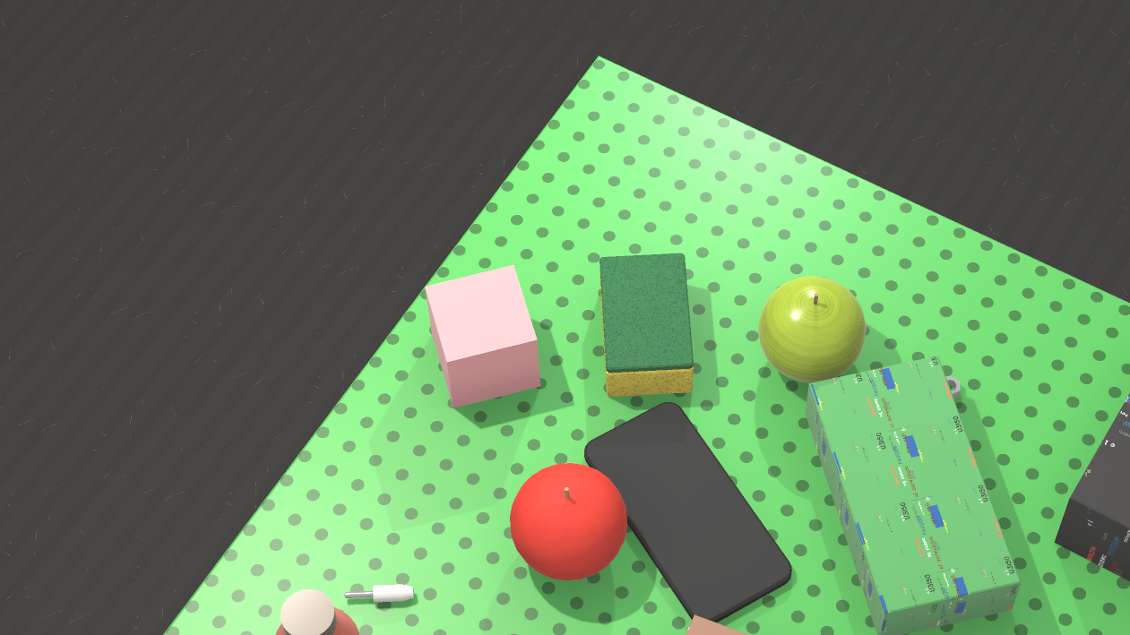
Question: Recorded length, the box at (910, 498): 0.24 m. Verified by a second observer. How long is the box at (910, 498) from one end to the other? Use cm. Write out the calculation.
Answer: Physical span = 24.0 cm (as stated)
So the length is 24.0 cm.
